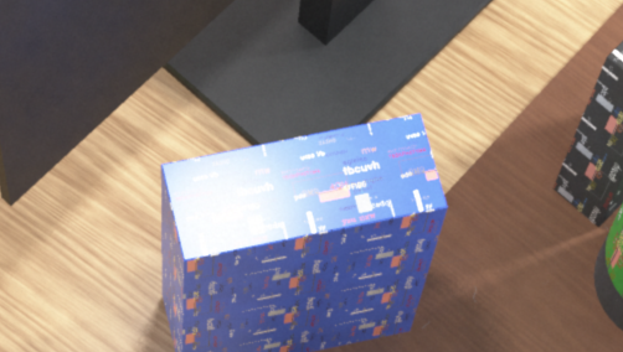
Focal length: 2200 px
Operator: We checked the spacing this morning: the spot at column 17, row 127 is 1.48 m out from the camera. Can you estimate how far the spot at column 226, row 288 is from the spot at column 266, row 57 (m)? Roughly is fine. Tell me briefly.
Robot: 0.32 m
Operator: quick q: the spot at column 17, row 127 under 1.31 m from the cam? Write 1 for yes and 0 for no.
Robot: 0
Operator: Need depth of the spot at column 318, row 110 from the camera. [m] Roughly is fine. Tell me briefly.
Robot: The depth is 1.78 m.
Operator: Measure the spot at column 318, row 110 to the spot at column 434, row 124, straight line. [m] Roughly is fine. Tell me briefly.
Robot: I get 0.1 m.
